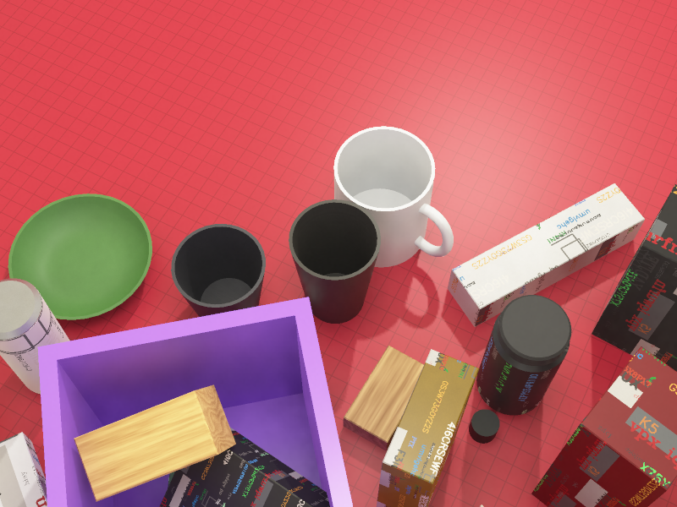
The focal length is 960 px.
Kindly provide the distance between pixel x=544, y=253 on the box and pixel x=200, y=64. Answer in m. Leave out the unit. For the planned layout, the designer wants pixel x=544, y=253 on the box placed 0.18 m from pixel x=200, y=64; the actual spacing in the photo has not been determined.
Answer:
0.423
